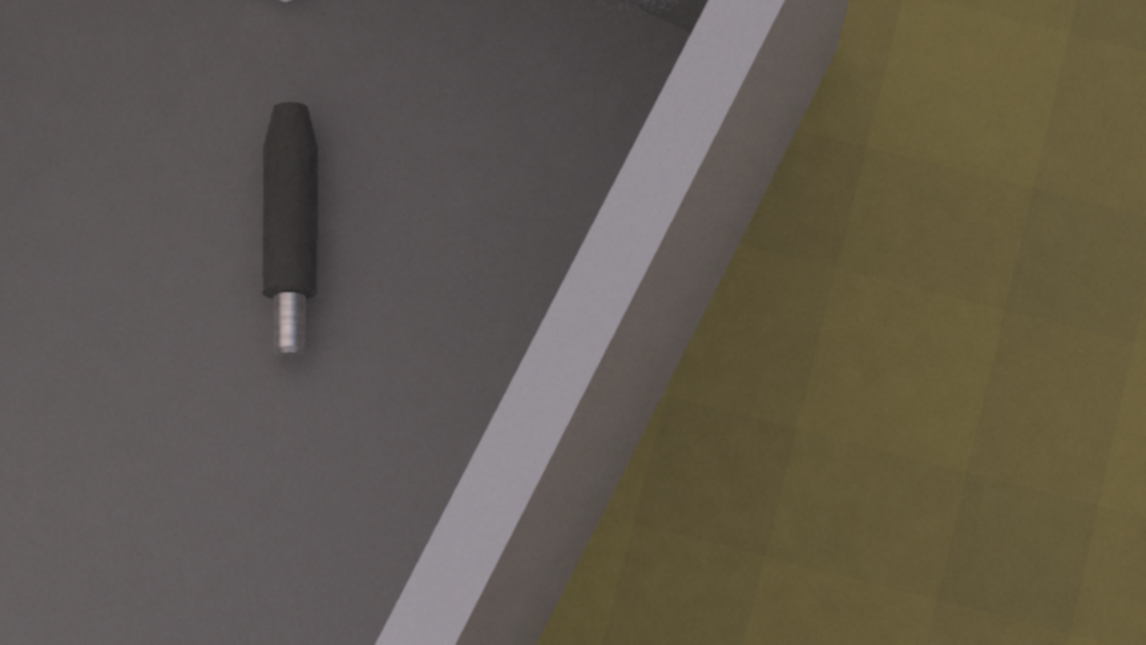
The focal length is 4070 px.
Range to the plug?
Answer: I'd estimate 688 millimeters.
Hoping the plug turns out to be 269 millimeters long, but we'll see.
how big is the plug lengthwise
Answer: close to 45 millimeters
